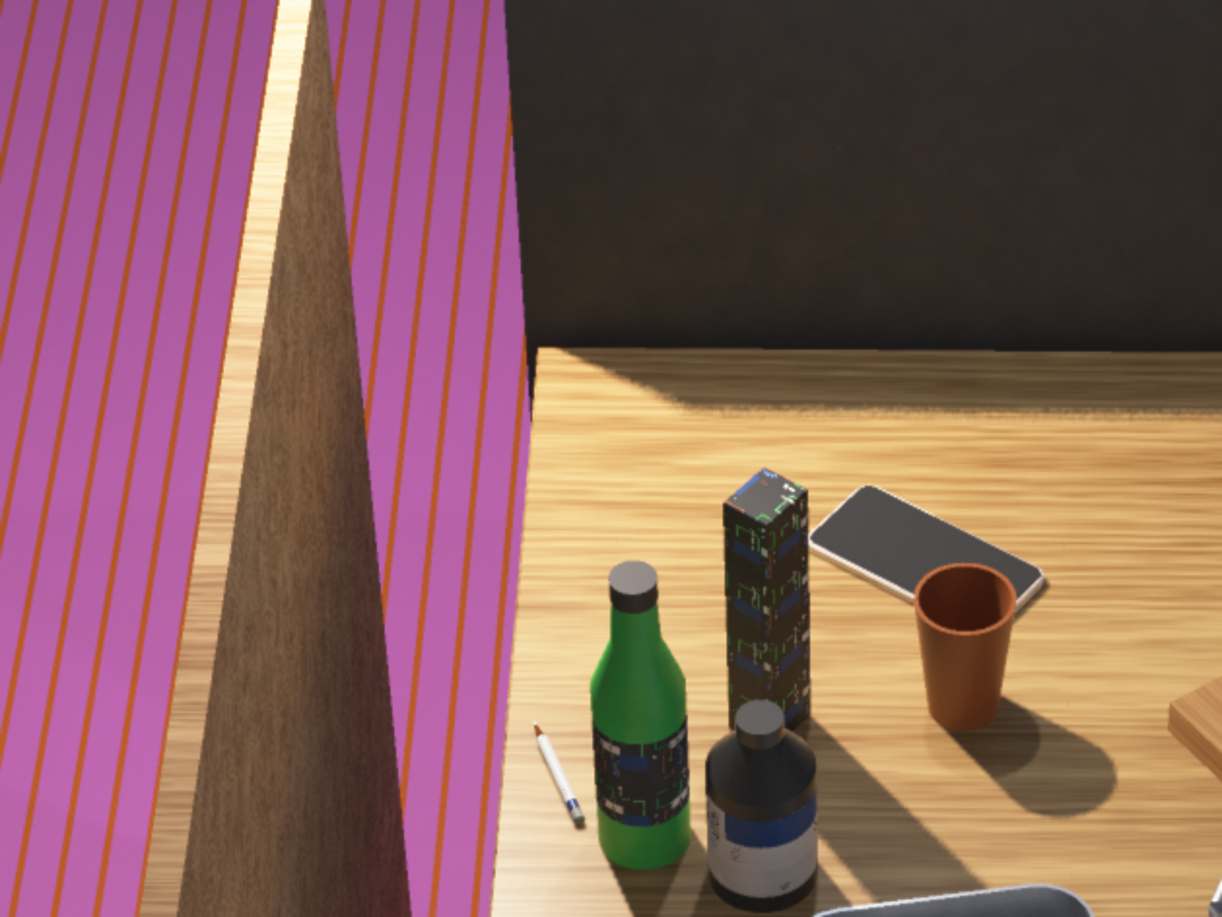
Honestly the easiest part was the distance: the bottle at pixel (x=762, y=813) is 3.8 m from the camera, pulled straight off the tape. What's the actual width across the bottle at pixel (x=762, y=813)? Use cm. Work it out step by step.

Distance = 380.0 cm, as given
Opposite edges: (706, 806), (816, 806)
Apparent size = 816 - 706 = 110 px
Focal length ~ 5020 px
Physical size = distance * apparent size / focal length = 380.0 * 110 / 5020 = 8.3 cm
